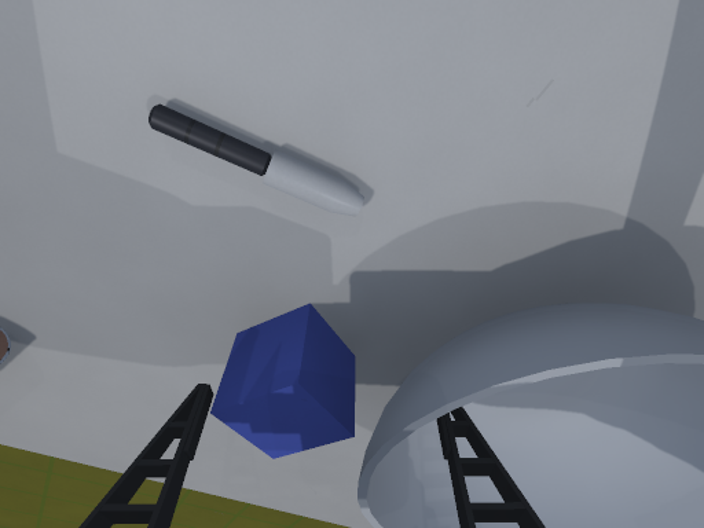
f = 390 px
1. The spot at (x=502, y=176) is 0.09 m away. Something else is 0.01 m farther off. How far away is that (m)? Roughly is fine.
0.1 m
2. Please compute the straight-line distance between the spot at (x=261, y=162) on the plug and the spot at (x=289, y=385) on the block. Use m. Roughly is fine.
About 0.05 m
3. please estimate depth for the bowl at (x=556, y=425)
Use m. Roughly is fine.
About 0.15 m
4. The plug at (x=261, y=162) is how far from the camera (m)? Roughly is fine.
About 0.08 m
